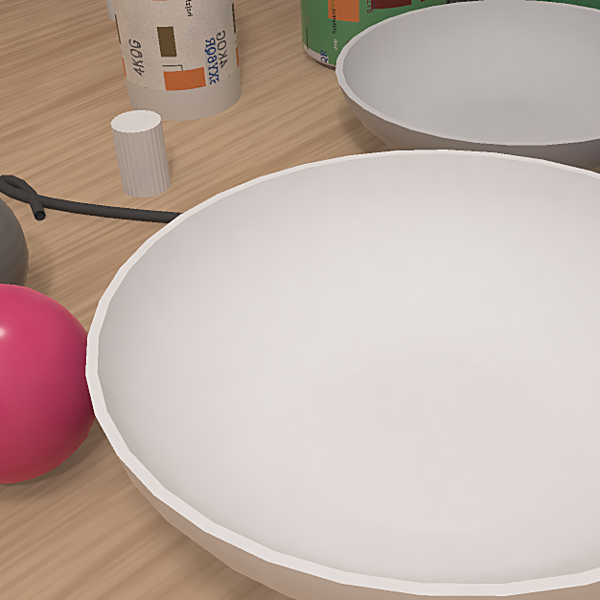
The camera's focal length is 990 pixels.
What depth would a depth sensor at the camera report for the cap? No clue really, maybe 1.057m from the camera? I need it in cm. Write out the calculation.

Real size ≈ 2.0 cm
Opposite edges: (117, 158), (164, 149)
Apparent size = √((164 − 117)² + (158 − 149)²) = 48 px
Distance = focal length × real size / apparent size = 990 × 2.0 / 48 = 41.2 cm
